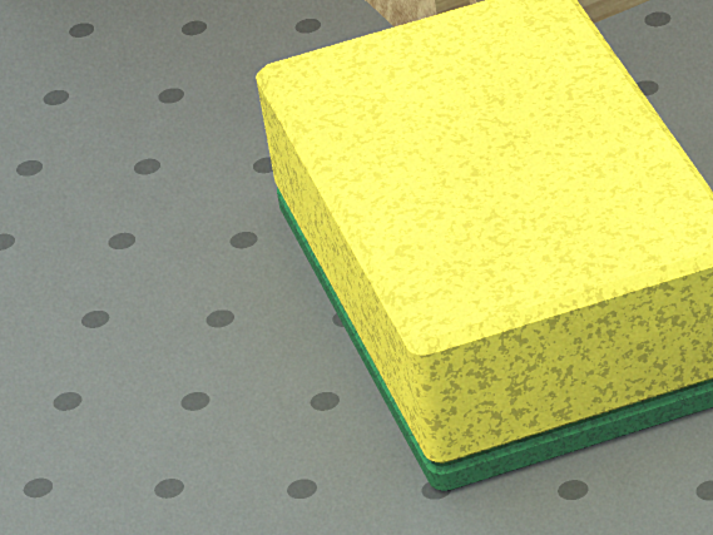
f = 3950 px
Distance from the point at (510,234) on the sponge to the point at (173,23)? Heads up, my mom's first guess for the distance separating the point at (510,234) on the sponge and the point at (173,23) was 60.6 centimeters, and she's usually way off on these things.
16.2 centimeters.

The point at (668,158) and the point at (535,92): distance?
3.6 centimeters.

